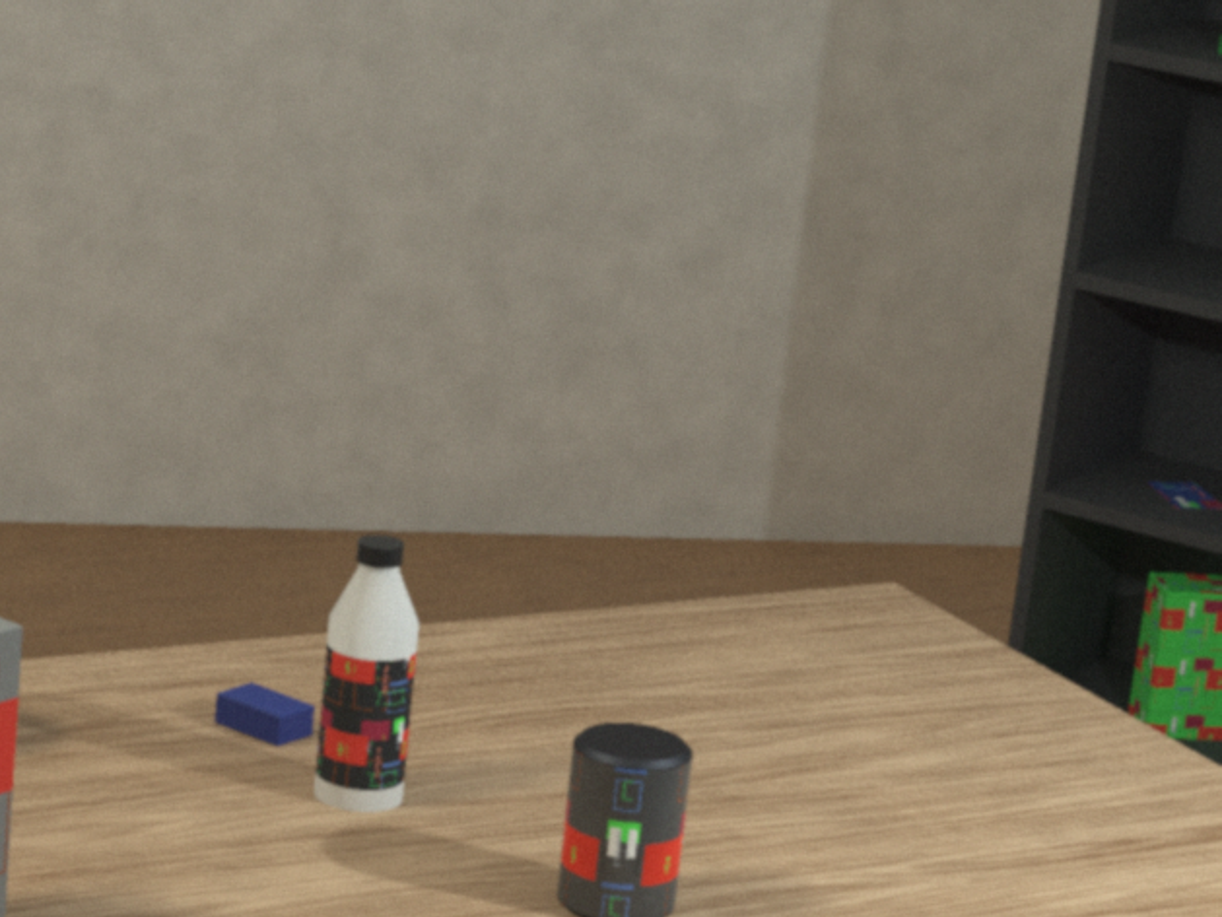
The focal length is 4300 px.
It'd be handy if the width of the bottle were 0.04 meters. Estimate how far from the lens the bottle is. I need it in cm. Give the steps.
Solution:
Physical span: about 5.8 cm
Endpoints: (324, 669), (413, 677)
Span in pixels = sqrt((413 - 324)^2 + (677 - 669)^2) = 89 px
Depth = focal length * physical span / span in pixels = 4300 * 5.8 / 89 = 280.2 cm
